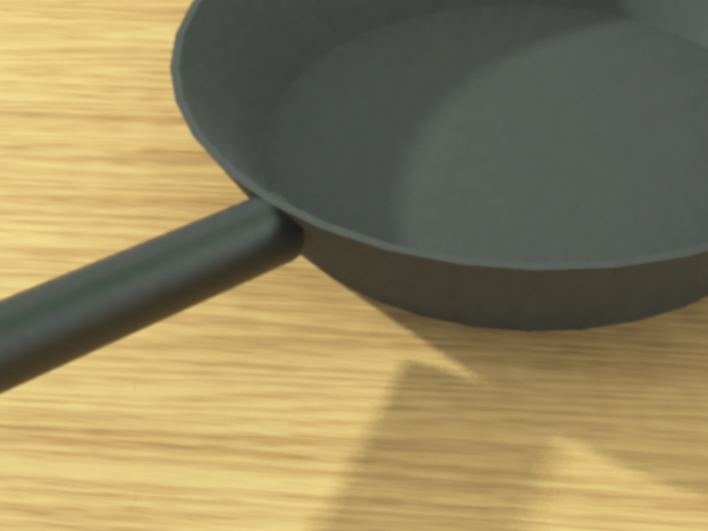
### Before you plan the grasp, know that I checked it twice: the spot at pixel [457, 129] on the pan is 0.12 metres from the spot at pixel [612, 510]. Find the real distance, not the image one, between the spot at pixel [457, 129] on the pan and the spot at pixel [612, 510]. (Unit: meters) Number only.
0.12

